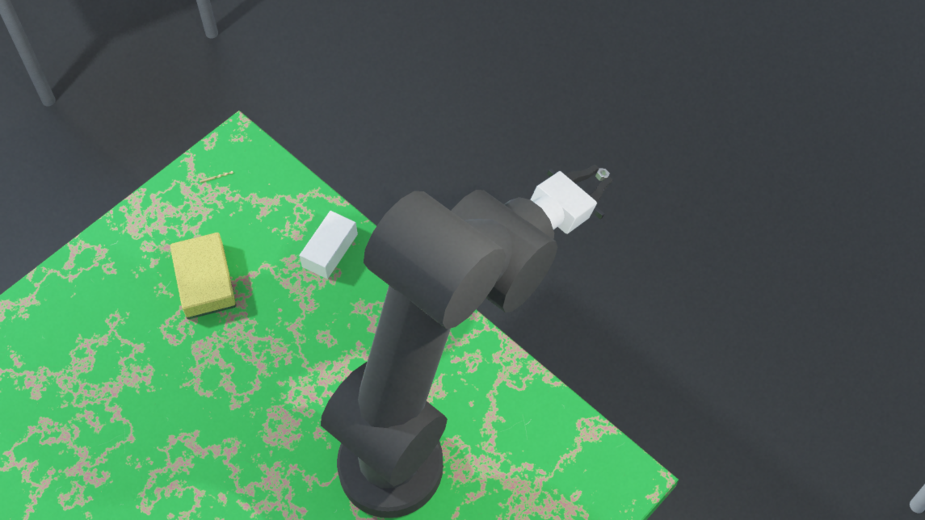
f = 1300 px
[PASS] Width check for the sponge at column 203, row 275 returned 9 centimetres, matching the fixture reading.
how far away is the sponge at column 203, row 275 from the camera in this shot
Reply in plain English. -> The camera is 233 centimetres from the sponge at column 203, row 275.
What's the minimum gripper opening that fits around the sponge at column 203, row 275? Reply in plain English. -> 9 centimetres wide.
